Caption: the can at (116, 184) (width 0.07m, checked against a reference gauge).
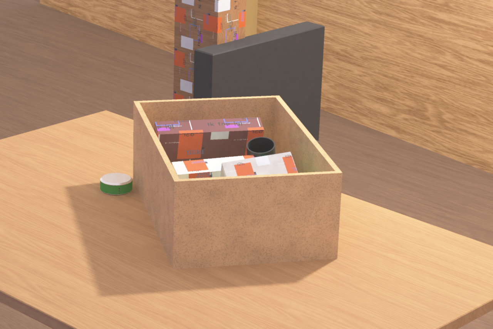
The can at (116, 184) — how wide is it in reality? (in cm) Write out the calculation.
Real span ≈ 7.0 cm (given)
No estimate is needed, so the answer is 7.0 cm.
